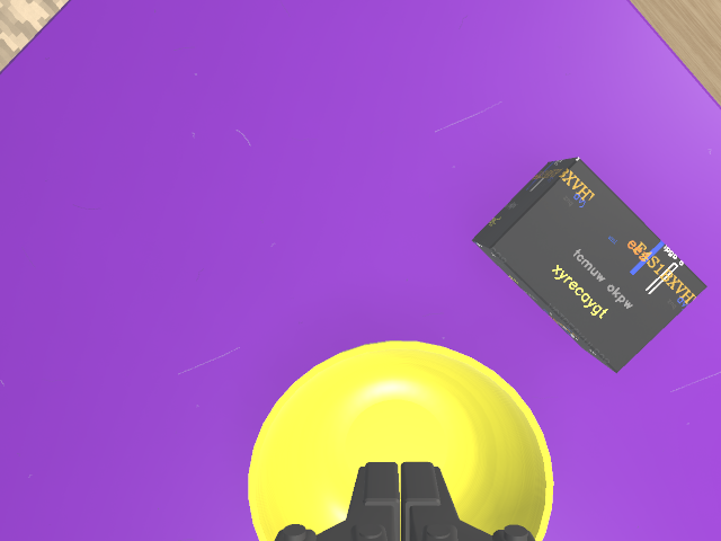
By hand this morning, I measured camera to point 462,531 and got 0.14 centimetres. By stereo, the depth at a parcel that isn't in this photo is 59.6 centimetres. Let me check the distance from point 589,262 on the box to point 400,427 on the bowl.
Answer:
around 12 centimetres
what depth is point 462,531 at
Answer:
I think there's been a mix-up: it looks like 13.2 centimetres, not 0.14 centimetres.
